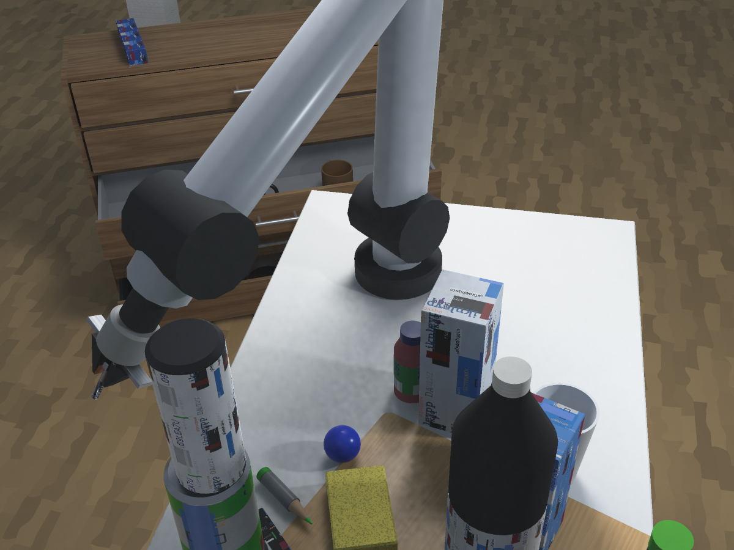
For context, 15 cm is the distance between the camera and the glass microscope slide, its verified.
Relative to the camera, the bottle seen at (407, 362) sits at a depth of 101.5 cm.
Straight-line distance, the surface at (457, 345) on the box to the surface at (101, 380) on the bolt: 39.8 cm.
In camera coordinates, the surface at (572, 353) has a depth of 112 cm.
